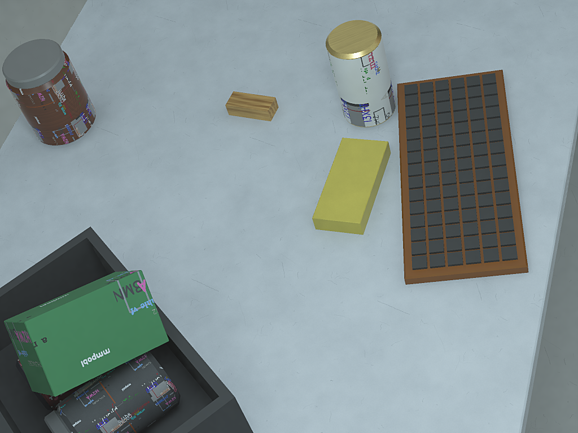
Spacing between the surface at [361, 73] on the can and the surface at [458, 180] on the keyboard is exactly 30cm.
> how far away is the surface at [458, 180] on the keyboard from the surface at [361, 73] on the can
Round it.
It comes to 30cm.
